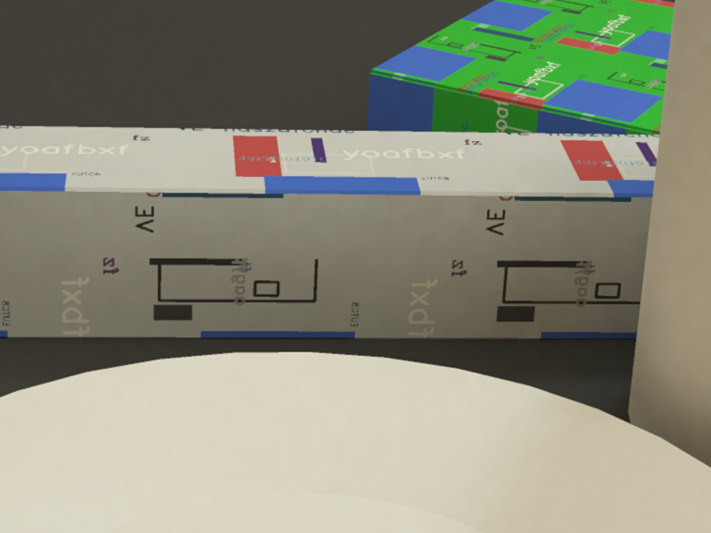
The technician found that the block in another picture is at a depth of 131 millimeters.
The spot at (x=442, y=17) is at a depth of 777 millimeters.
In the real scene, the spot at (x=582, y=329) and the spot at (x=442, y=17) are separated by 284 millimeters, point to point.
